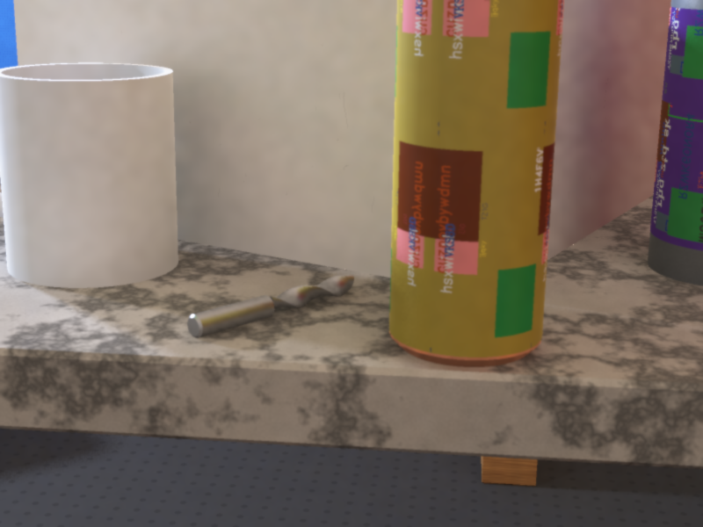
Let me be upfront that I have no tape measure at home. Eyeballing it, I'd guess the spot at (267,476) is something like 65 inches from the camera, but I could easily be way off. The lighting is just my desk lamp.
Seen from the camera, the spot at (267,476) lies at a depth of 82 inches.
